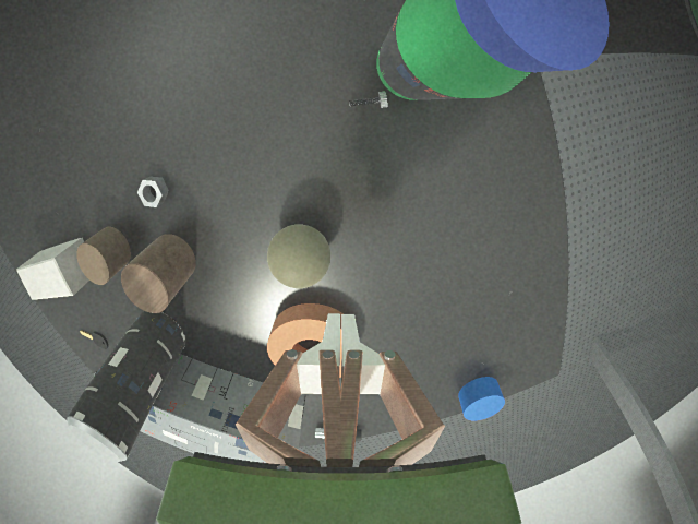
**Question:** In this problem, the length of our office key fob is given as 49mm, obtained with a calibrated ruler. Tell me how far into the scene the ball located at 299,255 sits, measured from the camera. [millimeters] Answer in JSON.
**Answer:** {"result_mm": 168}

